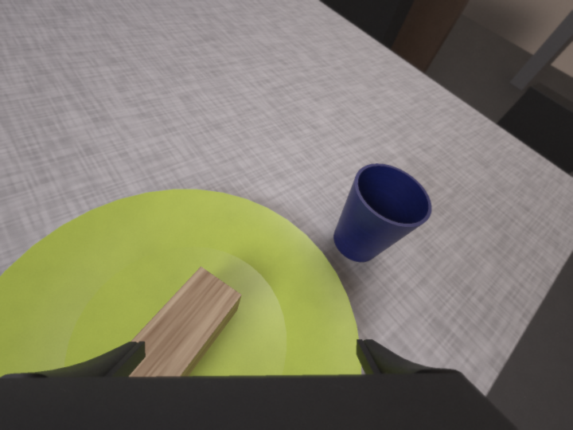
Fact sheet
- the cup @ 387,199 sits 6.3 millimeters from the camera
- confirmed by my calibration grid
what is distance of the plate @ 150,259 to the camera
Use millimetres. The plate @ 150,259 sits about 252 millimeters away.
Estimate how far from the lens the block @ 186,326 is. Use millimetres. Looks like 196 millimeters.
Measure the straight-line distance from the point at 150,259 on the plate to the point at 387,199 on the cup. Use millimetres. Approximately 226 millimeters.
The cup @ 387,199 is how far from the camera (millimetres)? I think there's been a mix-up: it looks like 298 millimeters, not 6.3 millimeters.
